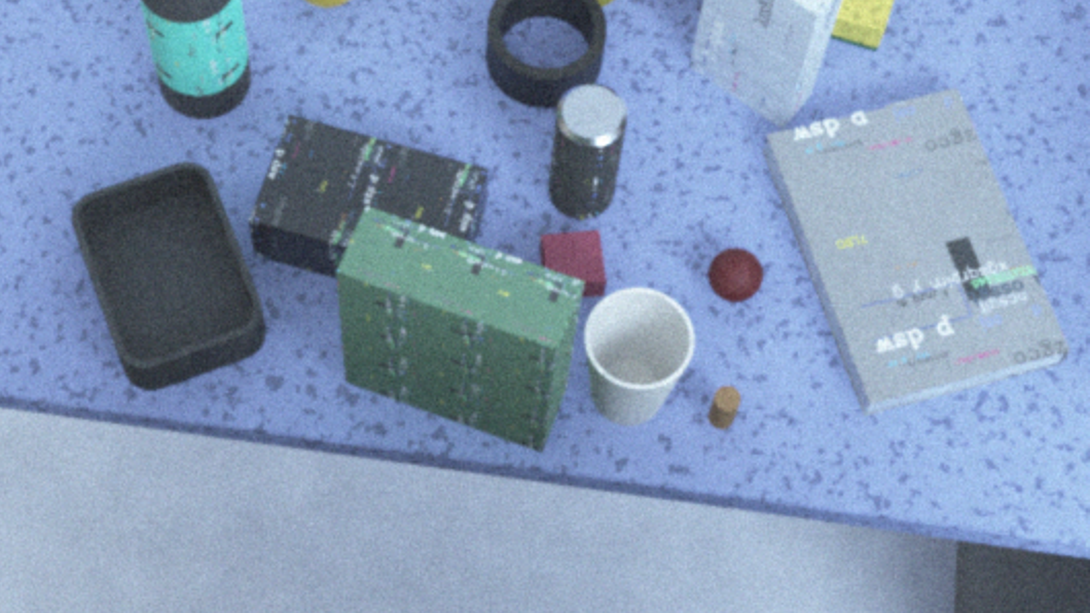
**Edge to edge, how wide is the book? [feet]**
0.5 ft

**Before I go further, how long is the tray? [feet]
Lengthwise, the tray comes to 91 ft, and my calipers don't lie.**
It looks closer to 0.5 ft, so I'd double-check that 91 ft.

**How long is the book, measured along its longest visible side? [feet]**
0.8 ft

